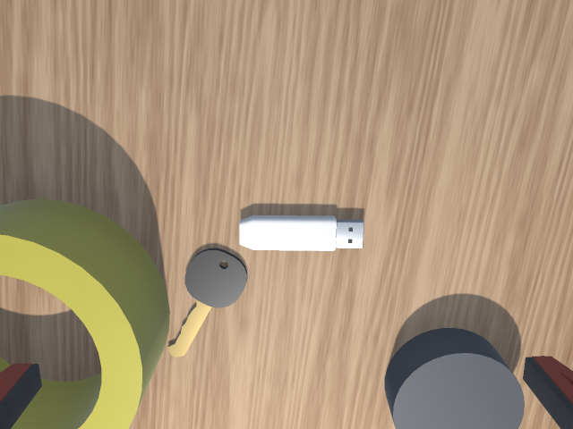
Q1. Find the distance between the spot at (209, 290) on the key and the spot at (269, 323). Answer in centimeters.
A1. approximately 3.2 centimetres

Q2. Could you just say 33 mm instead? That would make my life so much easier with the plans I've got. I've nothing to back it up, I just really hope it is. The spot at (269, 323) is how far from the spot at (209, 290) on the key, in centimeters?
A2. approximately 3.2 centimetres

